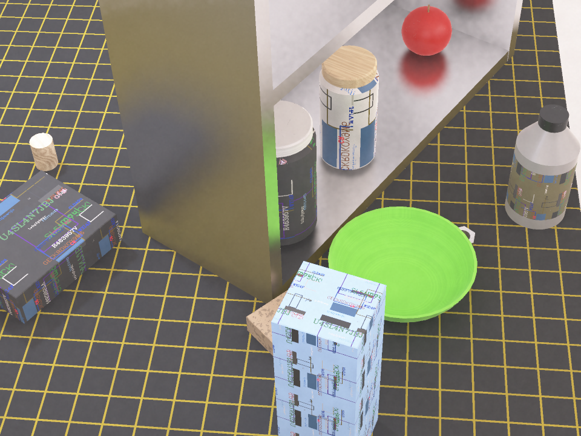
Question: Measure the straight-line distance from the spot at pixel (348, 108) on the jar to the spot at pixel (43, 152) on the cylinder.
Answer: Taking depth into account, the spot at pixel (348, 108) on the jar and the spot at pixel (43, 152) on the cylinder are 0.367m apart.

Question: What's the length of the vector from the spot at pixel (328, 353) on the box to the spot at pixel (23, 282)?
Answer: Straight-line distance, the spot at pixel (328, 353) on the box to the spot at pixel (23, 282): 0.391m.

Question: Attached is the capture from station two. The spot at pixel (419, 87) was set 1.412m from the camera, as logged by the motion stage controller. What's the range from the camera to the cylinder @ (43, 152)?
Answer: Measured from the camera, the cylinder @ (43, 152) is 1.322m away.

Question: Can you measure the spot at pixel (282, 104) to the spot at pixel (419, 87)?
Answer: The distance from the spot at pixel (282, 104) to the spot at pixel (419, 87) is 0.323m.

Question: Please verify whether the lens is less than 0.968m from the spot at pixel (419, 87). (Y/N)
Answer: N

